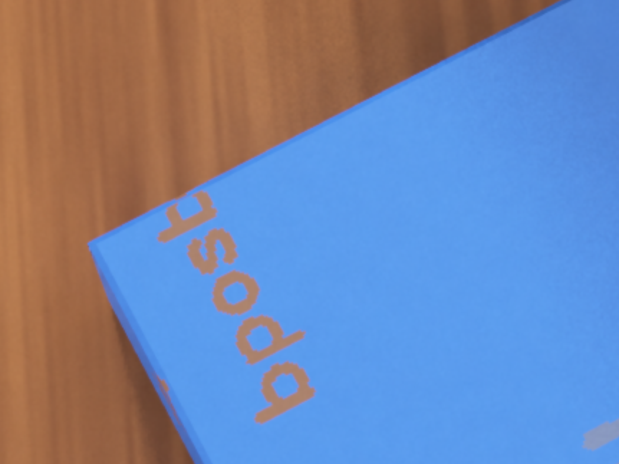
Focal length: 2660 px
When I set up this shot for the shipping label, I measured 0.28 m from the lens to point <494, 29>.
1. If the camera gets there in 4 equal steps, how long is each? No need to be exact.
That comes to 0.07 m.
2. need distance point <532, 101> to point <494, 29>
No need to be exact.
The straight-line distance between point <532, 101> and point <494, 29> is 0.03 m.
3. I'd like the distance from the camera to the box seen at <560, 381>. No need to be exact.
Along the camera's viewing axis, the box seen at <560, 381> is 0.25 m out.
